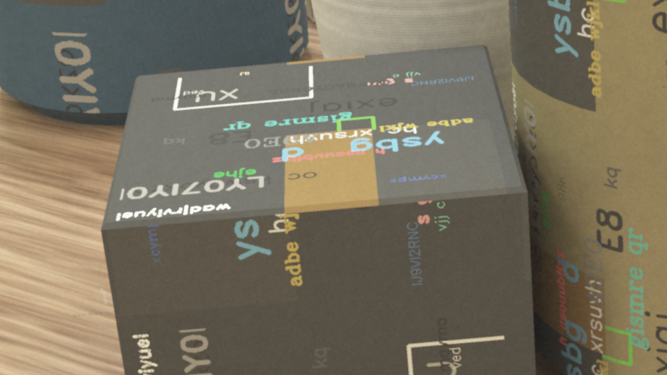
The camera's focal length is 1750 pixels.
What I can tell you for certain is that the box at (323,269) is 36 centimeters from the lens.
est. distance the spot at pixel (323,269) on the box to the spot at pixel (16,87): 25 centimeters
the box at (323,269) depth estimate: 36 centimeters
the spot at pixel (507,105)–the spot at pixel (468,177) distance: 11 centimeters
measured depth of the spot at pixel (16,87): 59 centimeters
